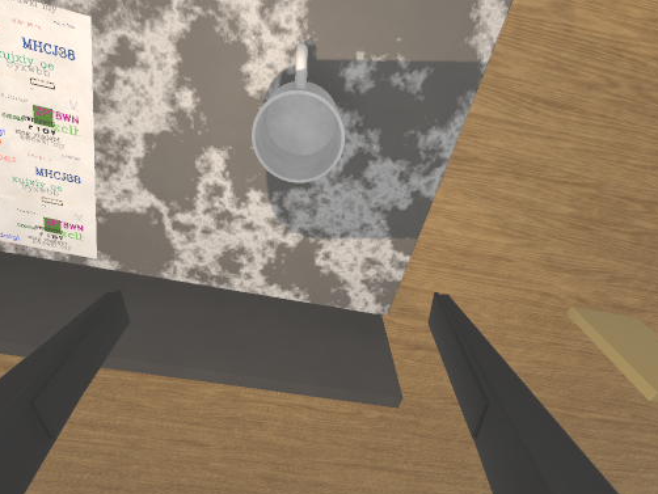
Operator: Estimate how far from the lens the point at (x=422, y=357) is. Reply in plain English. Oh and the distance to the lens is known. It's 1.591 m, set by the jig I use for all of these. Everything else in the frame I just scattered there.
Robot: The depth is 1.591 m.
